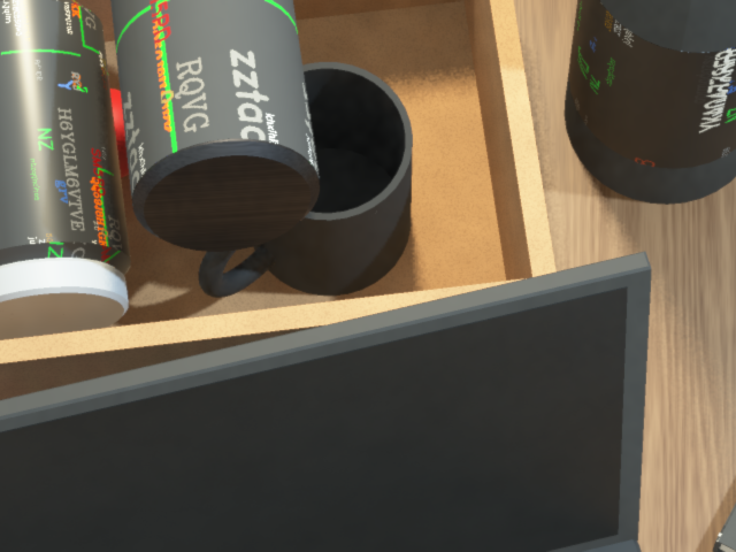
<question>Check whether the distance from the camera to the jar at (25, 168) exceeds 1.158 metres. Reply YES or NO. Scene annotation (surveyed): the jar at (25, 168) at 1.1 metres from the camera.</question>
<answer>NO</answer>
